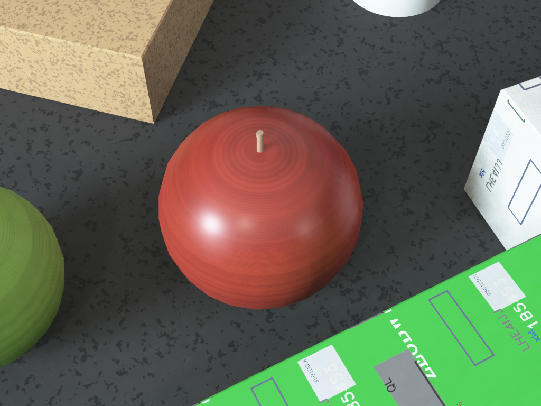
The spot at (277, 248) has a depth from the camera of 281 mm.
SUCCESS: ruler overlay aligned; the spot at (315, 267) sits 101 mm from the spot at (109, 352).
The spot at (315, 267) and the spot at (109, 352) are 101 mm apart.
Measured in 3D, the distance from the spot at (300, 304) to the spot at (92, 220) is 108 mm.
